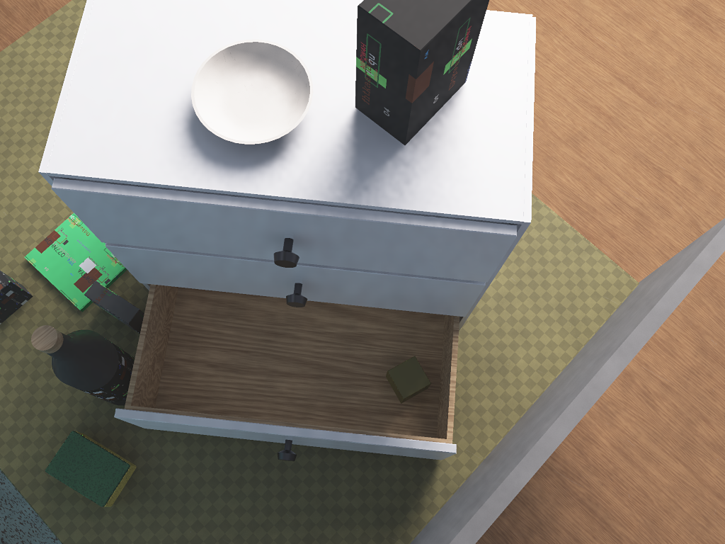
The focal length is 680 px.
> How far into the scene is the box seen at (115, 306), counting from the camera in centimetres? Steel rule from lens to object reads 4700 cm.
It looks closer to 104 cm, so I'd double-check that 4700 cm.
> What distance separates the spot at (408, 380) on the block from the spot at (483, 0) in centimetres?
60 cm.
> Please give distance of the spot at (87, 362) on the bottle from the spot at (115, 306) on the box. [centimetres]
19 cm.
